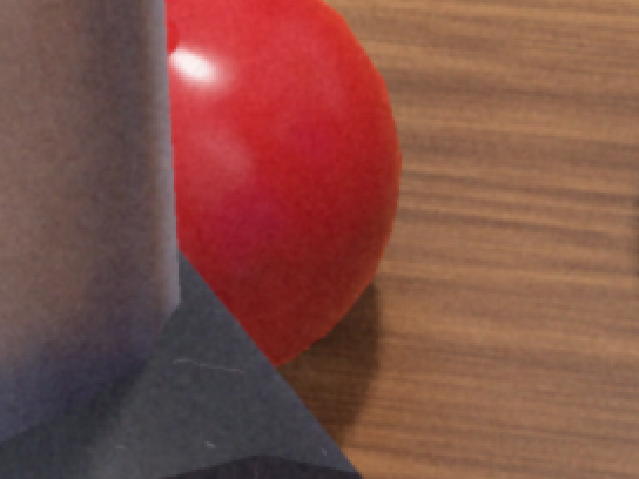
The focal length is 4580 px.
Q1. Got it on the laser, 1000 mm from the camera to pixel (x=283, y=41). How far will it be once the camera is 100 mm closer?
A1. 900 mm.

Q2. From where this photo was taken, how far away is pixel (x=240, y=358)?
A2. 802 mm.

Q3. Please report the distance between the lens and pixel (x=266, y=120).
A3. 989 mm.

